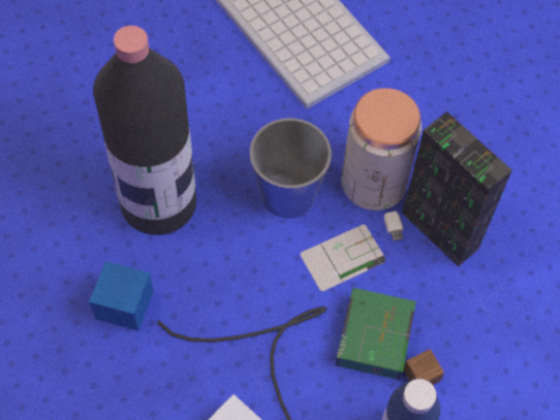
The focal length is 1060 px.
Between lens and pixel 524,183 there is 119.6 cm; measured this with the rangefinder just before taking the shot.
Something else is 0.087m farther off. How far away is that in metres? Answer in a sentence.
That comes to 1.283m.
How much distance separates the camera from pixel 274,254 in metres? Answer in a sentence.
The depth is 1.148m.
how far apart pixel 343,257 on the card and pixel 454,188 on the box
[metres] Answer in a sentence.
I get 0.164m.
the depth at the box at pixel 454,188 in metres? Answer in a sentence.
It's 1.042m away.
